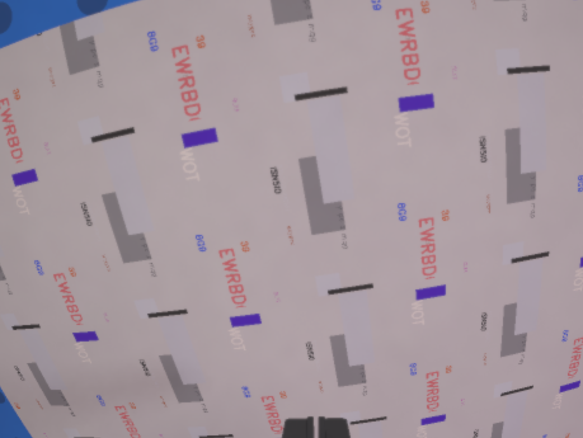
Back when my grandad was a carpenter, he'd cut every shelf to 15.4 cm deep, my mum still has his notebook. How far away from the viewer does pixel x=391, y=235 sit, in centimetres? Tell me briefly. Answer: 13.2 centimetres.
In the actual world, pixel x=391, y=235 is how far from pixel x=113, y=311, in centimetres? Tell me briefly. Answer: Somewhere around 9.2 centimetres.
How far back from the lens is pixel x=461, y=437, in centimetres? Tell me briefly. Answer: 16.5 centimetres, roughly.
